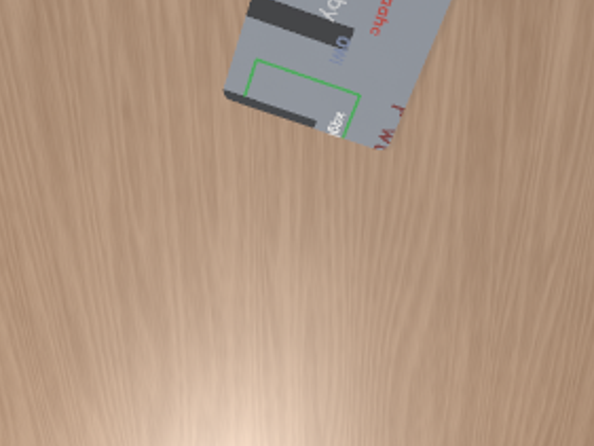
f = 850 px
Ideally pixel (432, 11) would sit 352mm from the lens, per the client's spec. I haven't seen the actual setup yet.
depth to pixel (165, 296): 305mm
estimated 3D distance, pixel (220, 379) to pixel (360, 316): 61mm
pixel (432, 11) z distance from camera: 238mm
